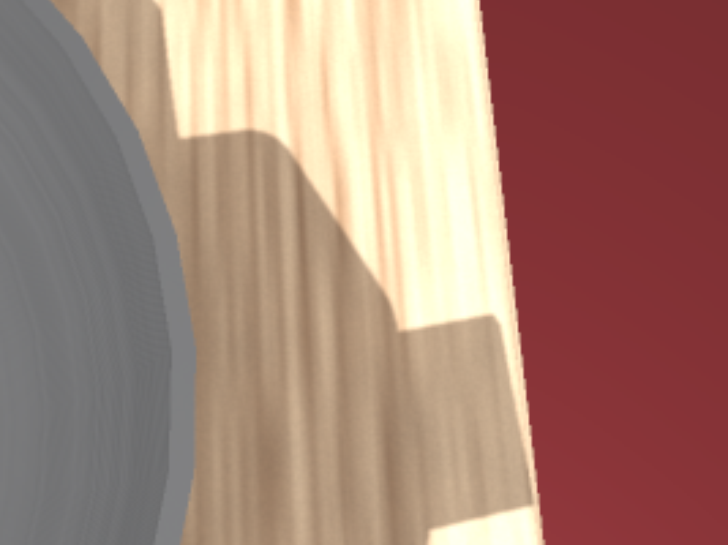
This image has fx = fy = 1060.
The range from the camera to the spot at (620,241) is 103.8 centimetres.
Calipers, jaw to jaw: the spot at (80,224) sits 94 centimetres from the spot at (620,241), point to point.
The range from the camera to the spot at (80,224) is 14.9 centimetres.
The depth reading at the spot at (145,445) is 13.2 centimetres.
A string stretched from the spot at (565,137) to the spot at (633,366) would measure 24.2 centimetres.
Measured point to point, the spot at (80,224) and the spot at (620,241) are 94 centimetres apart.
